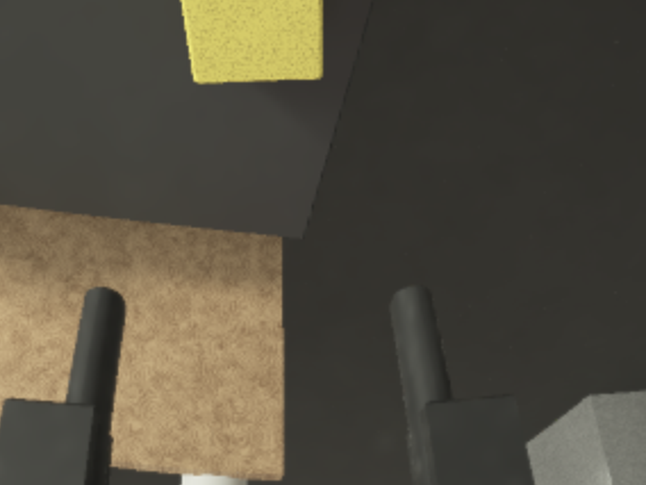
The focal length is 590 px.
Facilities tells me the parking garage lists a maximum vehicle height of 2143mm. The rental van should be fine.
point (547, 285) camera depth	1655mm
